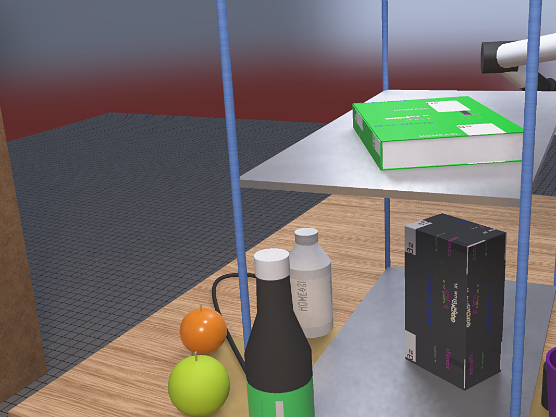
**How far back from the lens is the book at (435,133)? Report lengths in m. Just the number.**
0.657

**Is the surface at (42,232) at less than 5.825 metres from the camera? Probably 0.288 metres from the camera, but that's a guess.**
yep

